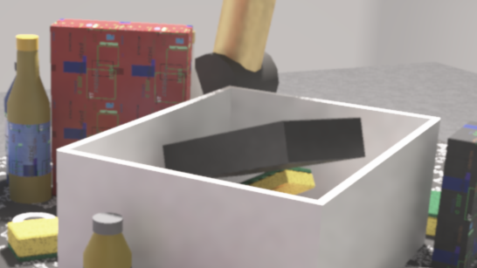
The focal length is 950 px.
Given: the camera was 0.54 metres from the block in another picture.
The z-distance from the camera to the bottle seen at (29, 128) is 1.3 metres.
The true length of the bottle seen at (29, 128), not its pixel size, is 0.23 metres.
